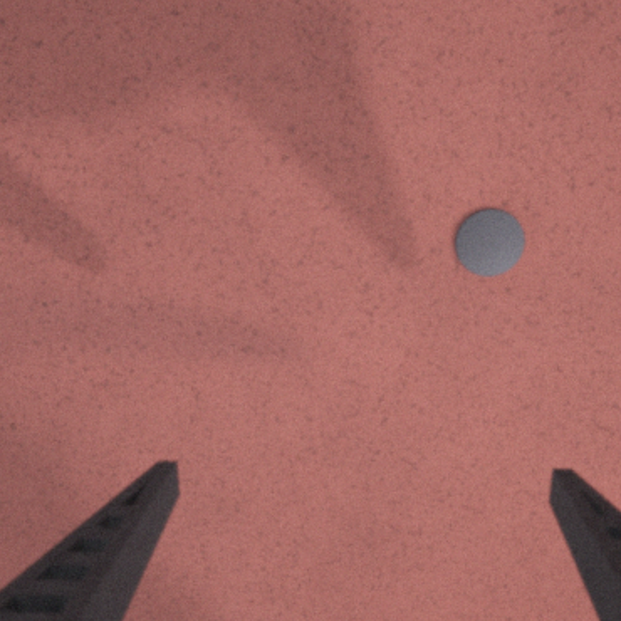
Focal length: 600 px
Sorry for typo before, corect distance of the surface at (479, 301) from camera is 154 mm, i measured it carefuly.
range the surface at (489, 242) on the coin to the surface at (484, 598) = 113 mm.
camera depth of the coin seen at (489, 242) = 147 mm.
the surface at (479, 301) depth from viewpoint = 154 mm.
